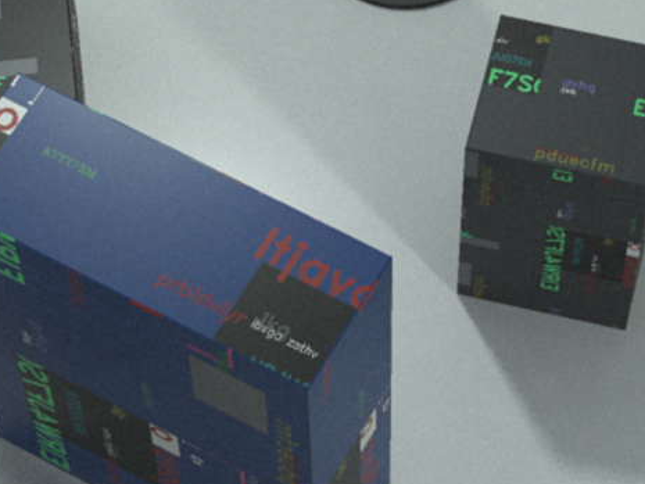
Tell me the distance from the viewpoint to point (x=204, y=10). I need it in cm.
133.7 cm
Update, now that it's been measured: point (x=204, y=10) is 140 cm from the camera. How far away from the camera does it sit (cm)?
140 cm
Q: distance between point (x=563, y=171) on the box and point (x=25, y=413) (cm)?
26.1 cm
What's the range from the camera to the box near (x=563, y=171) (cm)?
119.8 cm
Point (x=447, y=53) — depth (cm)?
138.6 cm
